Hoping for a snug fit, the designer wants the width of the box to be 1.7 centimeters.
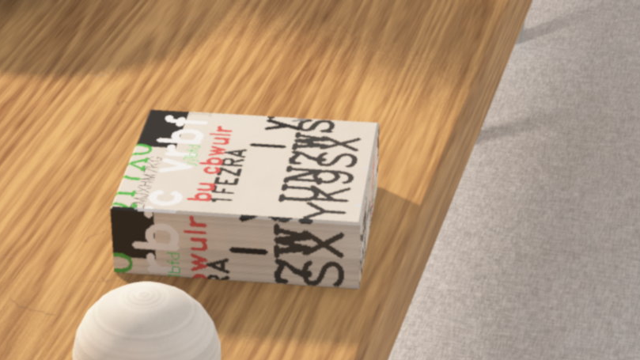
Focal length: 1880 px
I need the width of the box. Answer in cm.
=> ~8.3 centimeters
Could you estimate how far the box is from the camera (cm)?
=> ~60.7 centimeters
